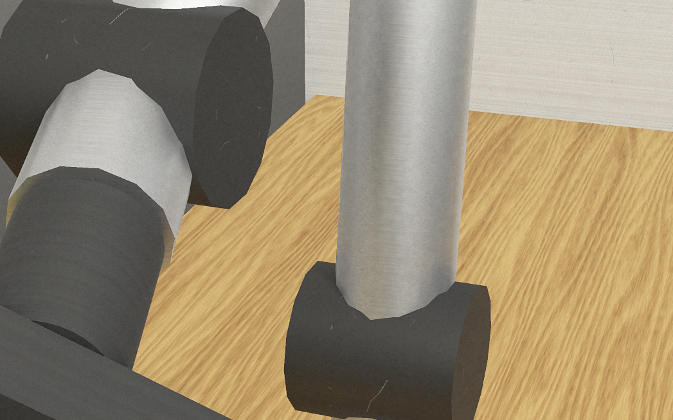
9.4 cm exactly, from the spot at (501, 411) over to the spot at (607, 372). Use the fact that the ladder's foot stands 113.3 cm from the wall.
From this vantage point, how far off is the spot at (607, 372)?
~95.8 cm

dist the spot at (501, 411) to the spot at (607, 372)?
9.4 cm

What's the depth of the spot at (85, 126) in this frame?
~42 cm

